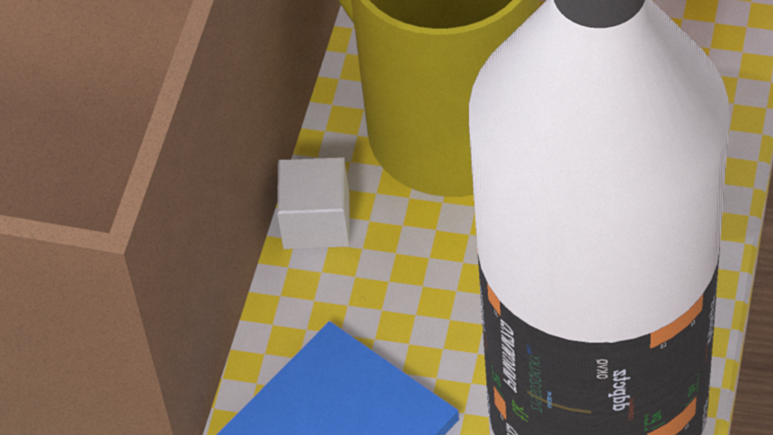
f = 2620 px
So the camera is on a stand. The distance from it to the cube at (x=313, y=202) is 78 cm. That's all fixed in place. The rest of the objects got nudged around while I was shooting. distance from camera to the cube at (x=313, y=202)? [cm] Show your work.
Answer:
Depth ≈ 78.0 cm, as given
So the depth is 78.0 cm.
